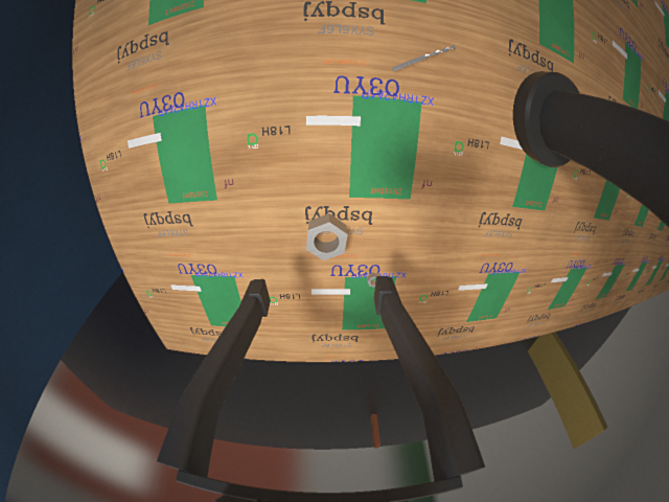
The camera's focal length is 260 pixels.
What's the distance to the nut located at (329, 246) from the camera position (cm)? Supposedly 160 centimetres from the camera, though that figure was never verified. 22.7 centimetres.
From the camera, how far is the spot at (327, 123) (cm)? Somewhere near 17.7 centimetres.
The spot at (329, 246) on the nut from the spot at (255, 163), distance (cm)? Just about 9.4 centimetres.
